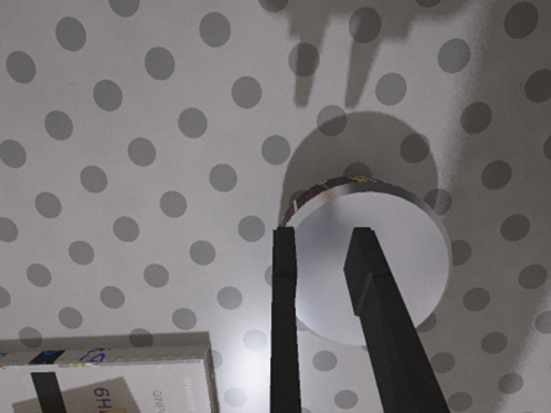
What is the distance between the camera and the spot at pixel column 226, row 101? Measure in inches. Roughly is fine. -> Its depth is about 6 inches.
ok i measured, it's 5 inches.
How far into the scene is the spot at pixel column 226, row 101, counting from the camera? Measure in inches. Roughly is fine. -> That's 5 inches.
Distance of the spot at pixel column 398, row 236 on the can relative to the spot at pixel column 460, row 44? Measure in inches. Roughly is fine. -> I get 4 inches.
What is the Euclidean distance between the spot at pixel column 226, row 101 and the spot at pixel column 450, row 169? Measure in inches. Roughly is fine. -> Straight line: 4 inches.
